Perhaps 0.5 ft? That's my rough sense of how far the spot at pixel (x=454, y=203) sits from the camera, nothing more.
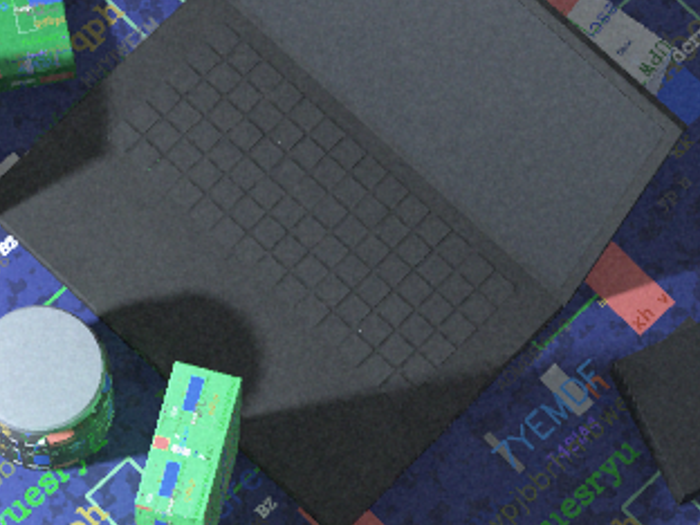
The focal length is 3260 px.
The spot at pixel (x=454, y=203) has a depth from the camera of 7 ft.
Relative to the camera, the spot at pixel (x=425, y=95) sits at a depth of 6.9 ft.
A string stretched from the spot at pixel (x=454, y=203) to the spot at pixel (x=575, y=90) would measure 0.5 ft.
